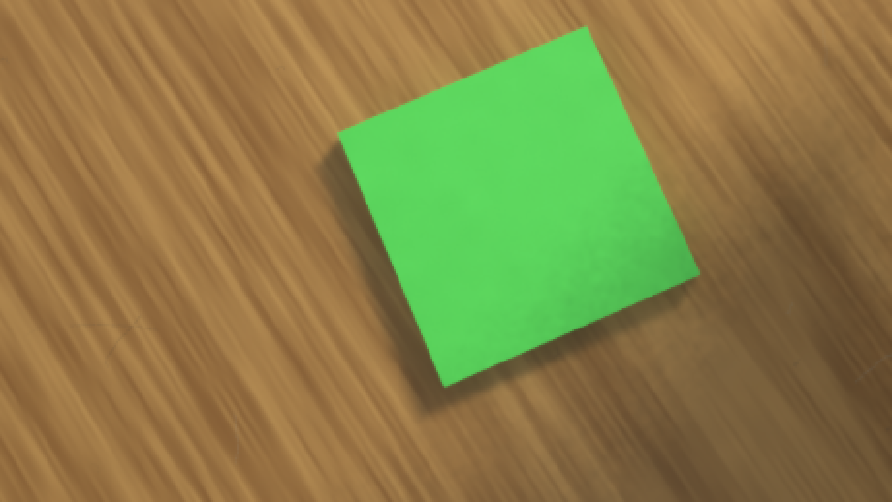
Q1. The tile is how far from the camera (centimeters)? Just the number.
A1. 25.2

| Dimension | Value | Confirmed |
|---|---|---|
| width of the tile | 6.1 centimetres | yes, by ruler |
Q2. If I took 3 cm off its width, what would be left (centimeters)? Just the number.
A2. 3.1

